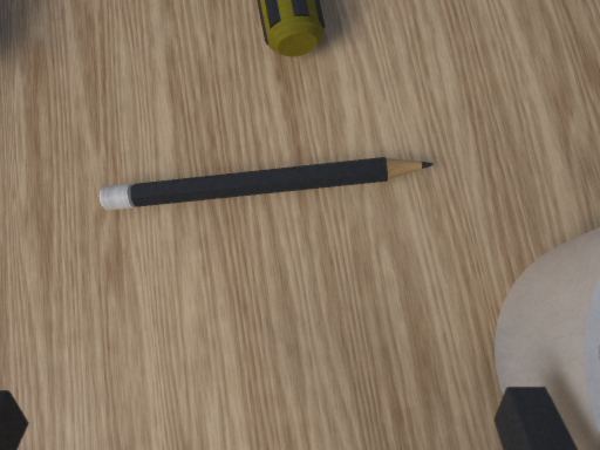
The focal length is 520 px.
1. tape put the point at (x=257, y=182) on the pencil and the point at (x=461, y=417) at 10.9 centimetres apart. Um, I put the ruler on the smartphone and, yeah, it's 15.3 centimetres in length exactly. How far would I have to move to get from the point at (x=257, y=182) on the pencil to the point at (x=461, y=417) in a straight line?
10.9 centimetres
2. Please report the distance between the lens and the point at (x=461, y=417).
approximately 17.7 centimetres
